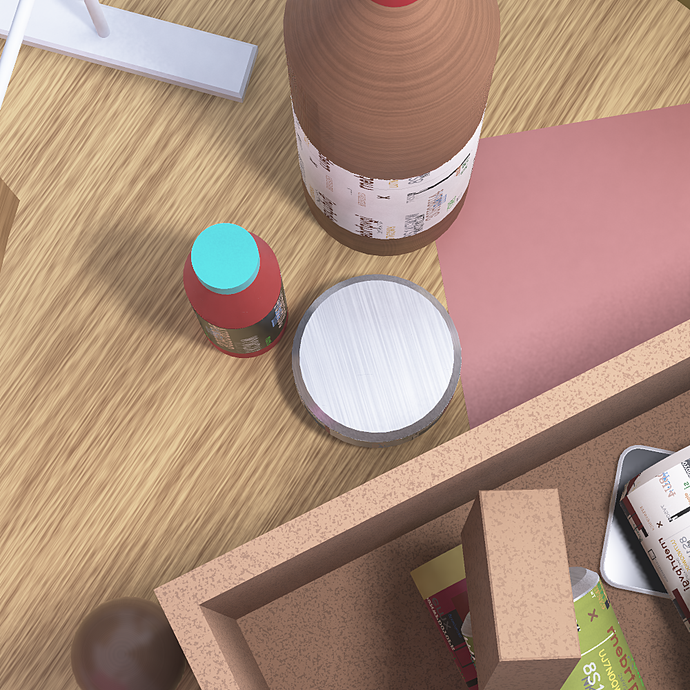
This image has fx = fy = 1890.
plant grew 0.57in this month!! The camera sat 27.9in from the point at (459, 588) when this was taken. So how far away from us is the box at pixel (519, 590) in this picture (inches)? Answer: 23.6in from the camera.
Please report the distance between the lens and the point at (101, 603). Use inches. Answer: 28.7in.
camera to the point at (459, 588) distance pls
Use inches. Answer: The depth is 27.9in.
